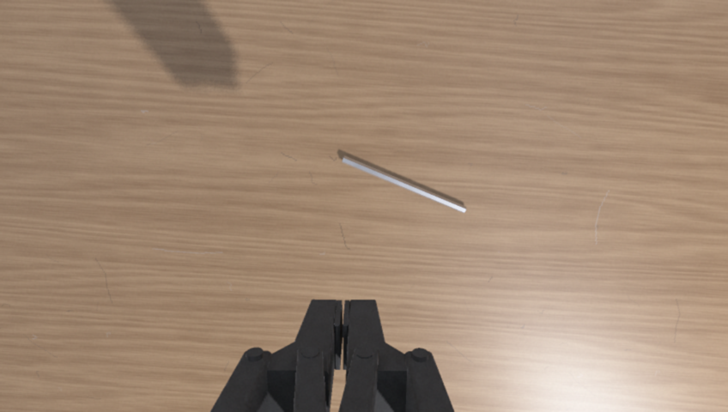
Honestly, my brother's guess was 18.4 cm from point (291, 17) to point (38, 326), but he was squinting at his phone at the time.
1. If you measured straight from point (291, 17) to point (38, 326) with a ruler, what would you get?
21.9 cm.
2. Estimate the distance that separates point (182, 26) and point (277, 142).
6.6 cm.
